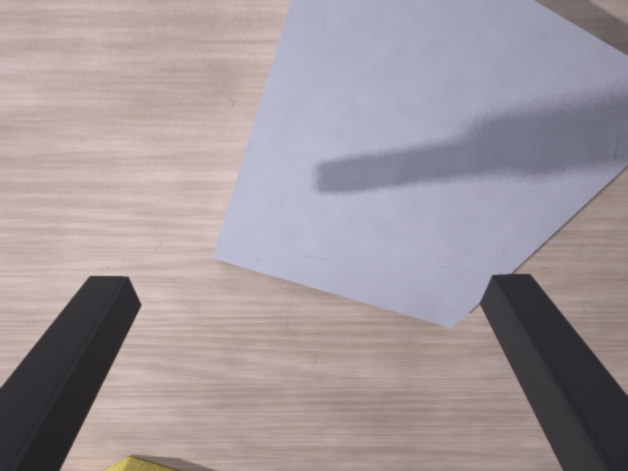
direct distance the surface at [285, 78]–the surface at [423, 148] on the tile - 4.3 centimeters.
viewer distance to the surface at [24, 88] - 9.8 centimeters.
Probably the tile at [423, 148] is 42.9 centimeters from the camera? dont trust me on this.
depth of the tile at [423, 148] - 9.9 centimeters.
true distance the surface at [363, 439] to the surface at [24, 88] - 26.1 centimeters.
